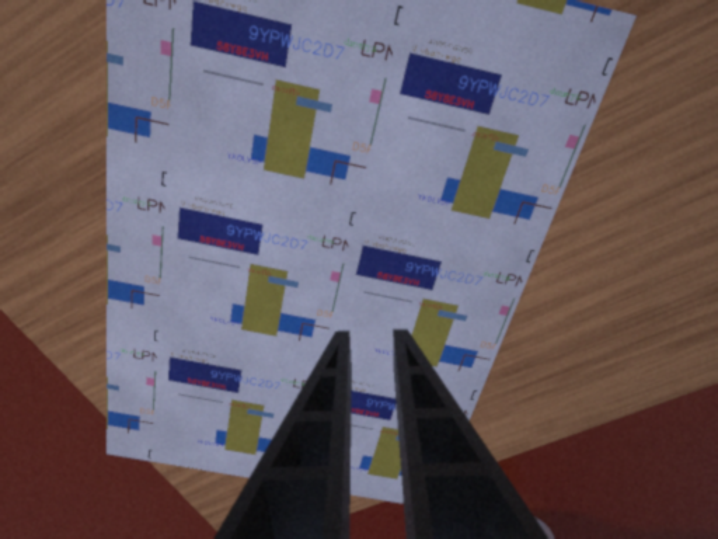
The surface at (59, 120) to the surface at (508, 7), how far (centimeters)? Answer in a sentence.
The distance from the surface at (59, 120) to the surface at (508, 7) is 19.9cm.
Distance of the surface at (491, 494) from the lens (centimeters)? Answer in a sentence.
The surface at (491, 494) sits 9.8cm from the camera.
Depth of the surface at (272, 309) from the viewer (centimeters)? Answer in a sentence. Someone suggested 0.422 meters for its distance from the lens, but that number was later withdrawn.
Measured from the camera, the surface at (272, 309) is 27.7cm away.
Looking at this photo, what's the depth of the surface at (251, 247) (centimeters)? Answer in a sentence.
The range from the camera to the surface at (251, 247) is 26.1cm.
